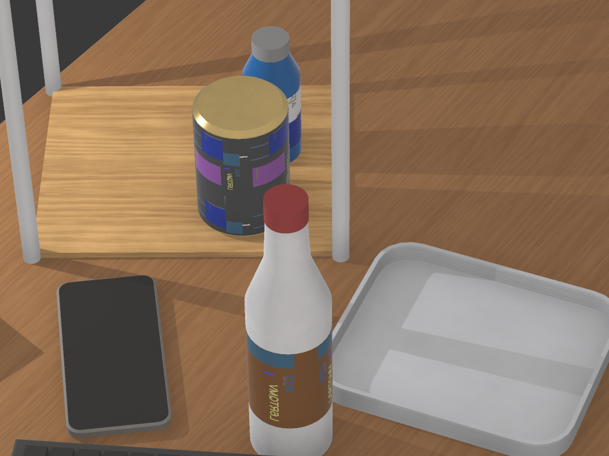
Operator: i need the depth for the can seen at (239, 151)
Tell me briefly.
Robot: Approximately 1.79 meters.
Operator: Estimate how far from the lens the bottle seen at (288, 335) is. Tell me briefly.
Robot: Roughly 1.6 meters.
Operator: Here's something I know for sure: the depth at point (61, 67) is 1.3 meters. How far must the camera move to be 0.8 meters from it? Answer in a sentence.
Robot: That comes to 0.5 meters.
